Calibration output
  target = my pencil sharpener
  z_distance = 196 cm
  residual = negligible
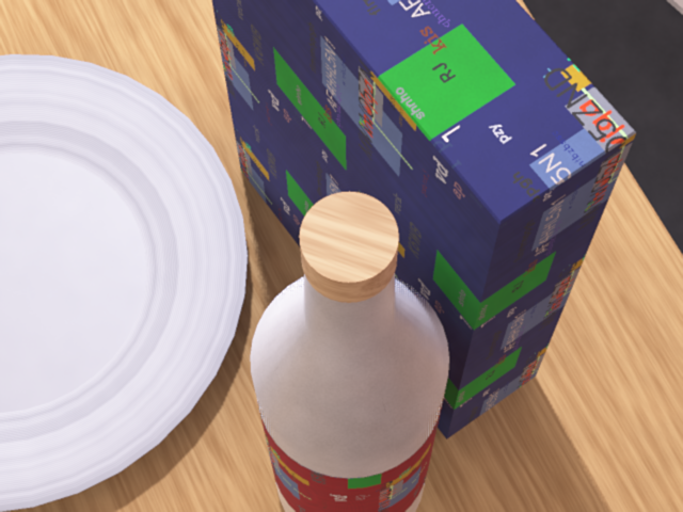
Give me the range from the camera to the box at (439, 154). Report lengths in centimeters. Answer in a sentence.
I'd say 45 cm.
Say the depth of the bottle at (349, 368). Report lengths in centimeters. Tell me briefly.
Close to 46 cm.
